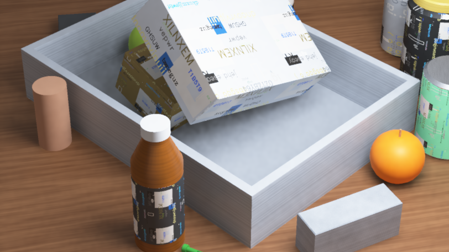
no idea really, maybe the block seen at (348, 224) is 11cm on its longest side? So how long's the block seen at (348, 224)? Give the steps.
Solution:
Depth ≈ 109.7 cm
Opposite edges: (295, 244), (402, 203)
Size in pixels = √((402 − 295)² + (244 − 203)²) = 115 px
Focal length ≈ 1020 px
Actual size = depth × size in pixels ÷ focal length = 109.7 × 115 ÷ 1020 = 12.4 cm
